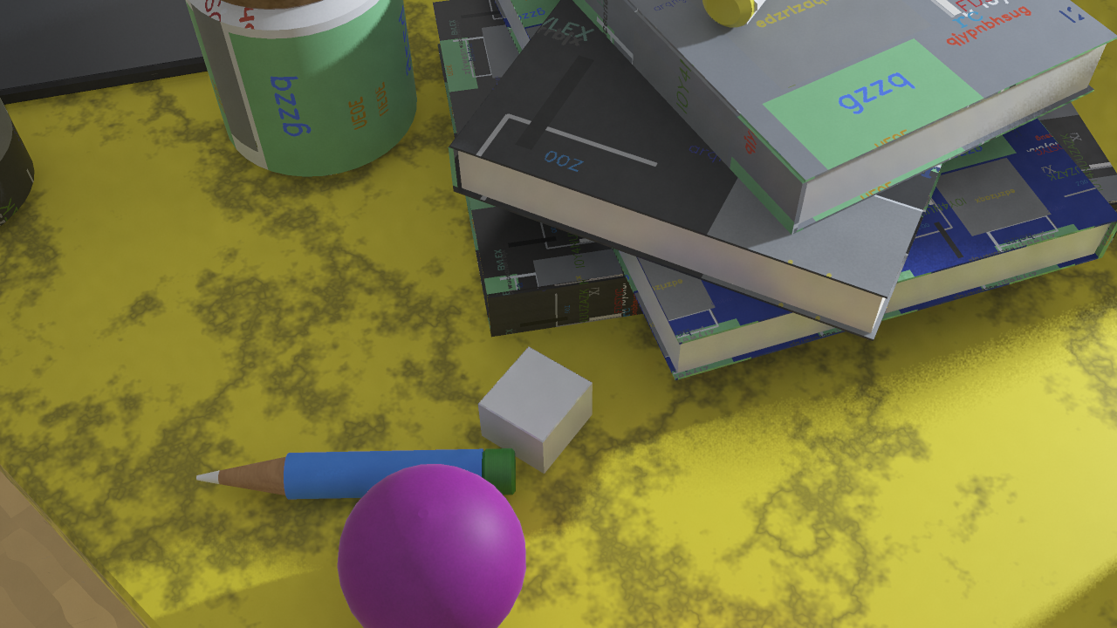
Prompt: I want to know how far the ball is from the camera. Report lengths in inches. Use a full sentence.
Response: Along the camera's viewing axis, the ball is 13.2 in out.

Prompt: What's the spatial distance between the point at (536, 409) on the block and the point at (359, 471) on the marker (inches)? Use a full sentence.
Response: The distance from the point at (536, 409) on the block to the point at (359, 471) on the marker is 2.4 in.

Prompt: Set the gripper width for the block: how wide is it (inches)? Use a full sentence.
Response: The true width of the block is 1.3 in.

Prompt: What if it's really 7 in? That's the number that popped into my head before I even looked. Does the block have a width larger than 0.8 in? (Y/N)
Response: Y

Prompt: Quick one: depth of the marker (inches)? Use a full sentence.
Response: The marker is at a depth of 15.7 in.

